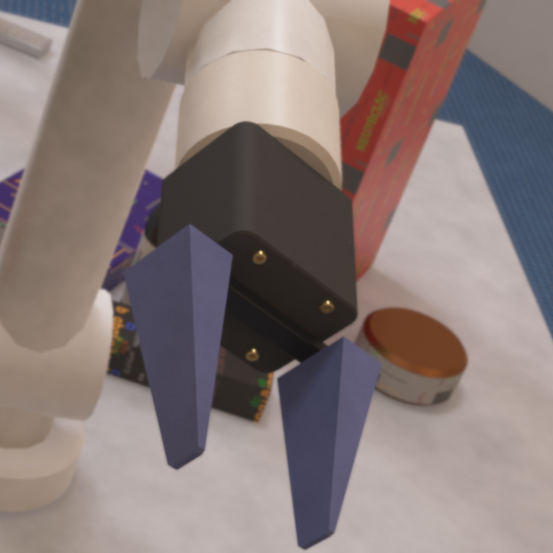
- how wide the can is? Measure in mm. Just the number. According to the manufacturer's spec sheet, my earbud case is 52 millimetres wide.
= 83
